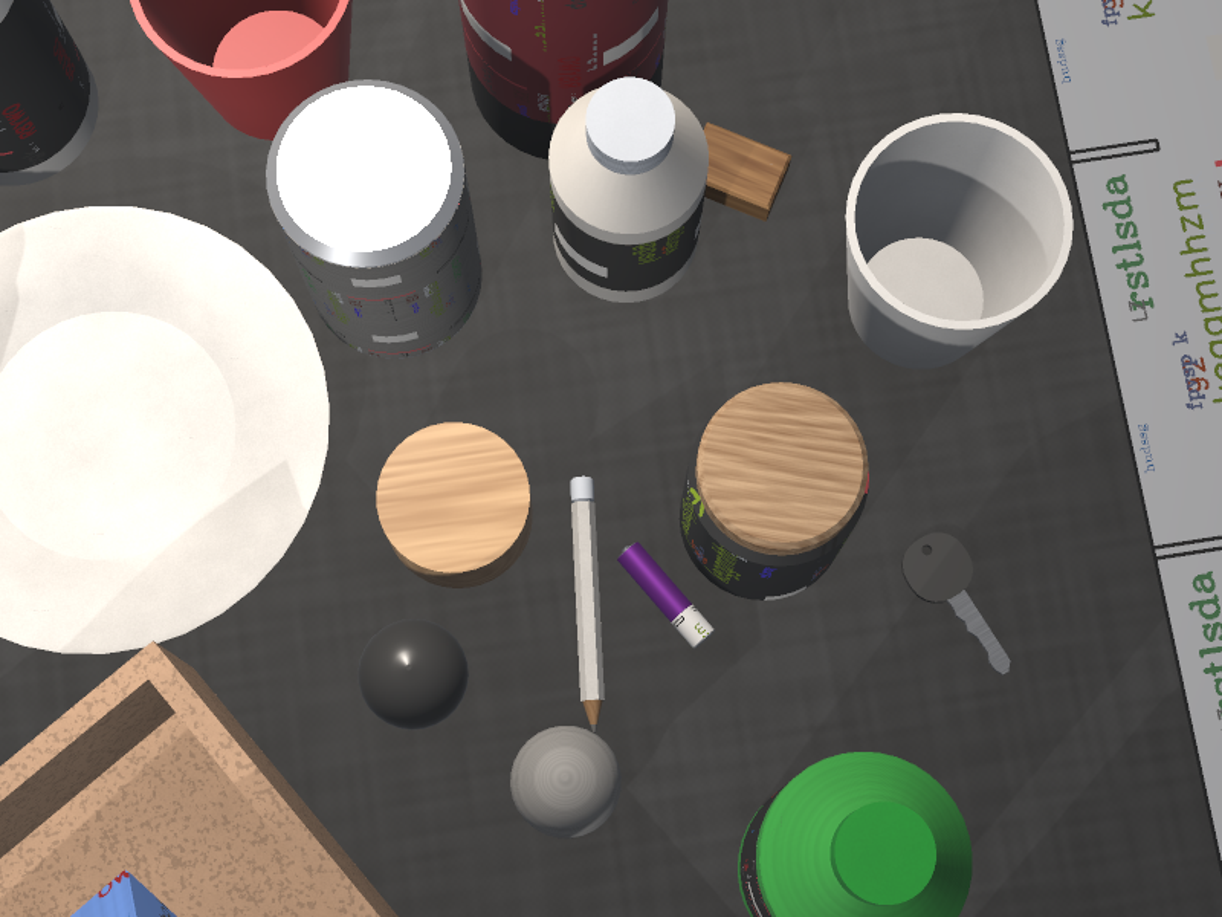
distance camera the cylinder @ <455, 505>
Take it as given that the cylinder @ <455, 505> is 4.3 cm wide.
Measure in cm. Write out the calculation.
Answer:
Real size = 4.3 cm, as given
Endpoints: (388, 539), (524, 470)
Apparent size = √((524 - 388)² + (539 - 470)²) = 153 px
Focal length ≈ 2150 px
Depth = focal length · real size / apparent size = 2150 · 4.3 / 153 = 60.4 cm
